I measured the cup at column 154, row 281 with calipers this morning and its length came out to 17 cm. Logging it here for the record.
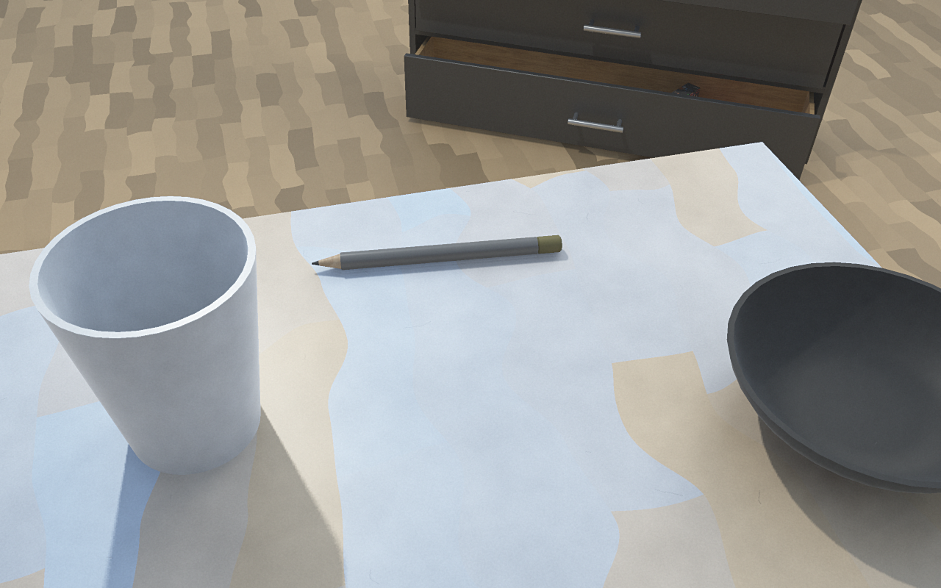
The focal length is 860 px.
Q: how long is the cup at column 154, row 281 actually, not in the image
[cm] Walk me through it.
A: Actual span ≈ 17.0 cm (your figure)
There's nothing to calculate: the length is 17.0 cm.
